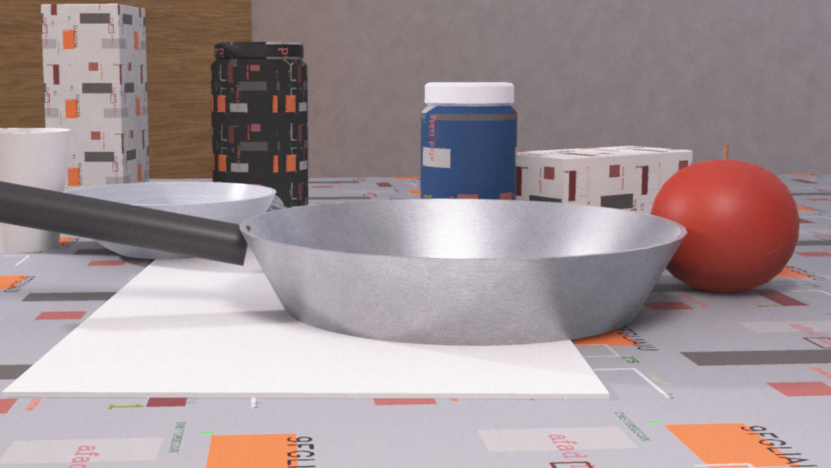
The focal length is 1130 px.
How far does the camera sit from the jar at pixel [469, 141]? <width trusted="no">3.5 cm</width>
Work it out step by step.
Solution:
True size ≈ 6.4 cm
Endpoints: (421, 140), (517, 141)
Apparent size = √((517 - 421)² + (141 - 140)²) = 96 px
Distance from the camera = focal length · true size / apparent size = 1130 · 6.4 / 96 = 75.3 cm
